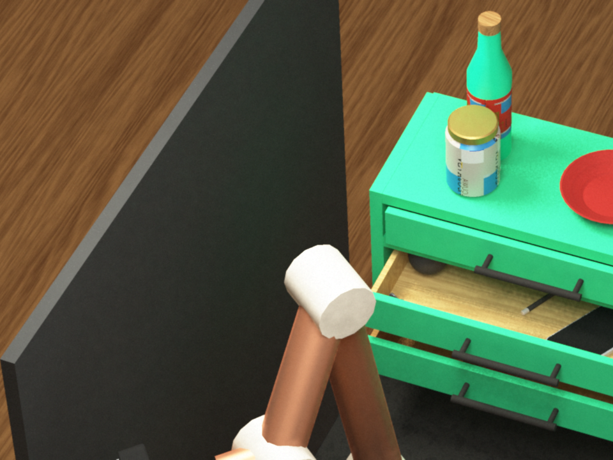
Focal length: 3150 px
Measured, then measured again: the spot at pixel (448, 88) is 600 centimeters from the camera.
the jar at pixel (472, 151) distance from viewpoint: 395 centimeters.
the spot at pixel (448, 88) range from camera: 600 centimeters.
